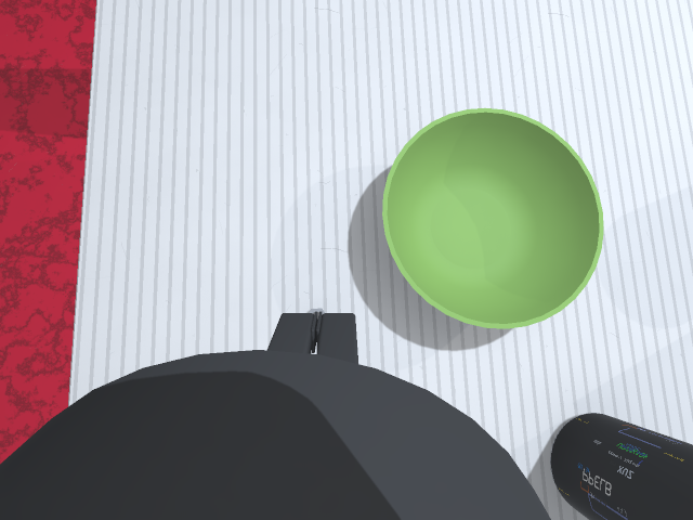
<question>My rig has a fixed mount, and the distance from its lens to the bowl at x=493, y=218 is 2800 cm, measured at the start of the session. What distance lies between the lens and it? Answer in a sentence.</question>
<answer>About 27.6 cm, going by the photo. Is 2800 cm a typo?</answer>
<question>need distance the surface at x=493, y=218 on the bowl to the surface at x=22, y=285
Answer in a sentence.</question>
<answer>It's about 125.6 cm.</answer>
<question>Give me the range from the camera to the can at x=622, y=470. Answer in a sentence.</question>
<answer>That's 19.9 cm.</answer>
